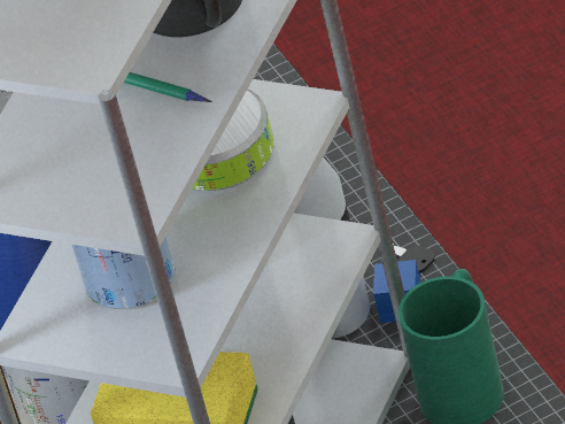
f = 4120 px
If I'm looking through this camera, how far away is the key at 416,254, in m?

3.33

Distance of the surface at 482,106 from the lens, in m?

4.44

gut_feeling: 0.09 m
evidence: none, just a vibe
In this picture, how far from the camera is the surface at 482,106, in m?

4.44

